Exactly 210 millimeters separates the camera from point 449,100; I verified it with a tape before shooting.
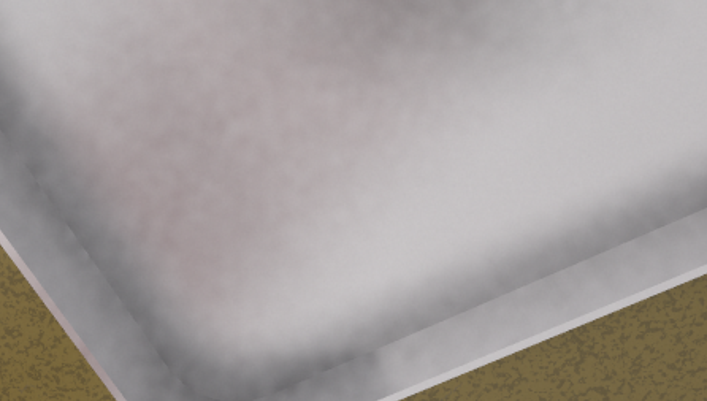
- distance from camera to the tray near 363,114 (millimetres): 213
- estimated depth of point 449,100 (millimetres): 210
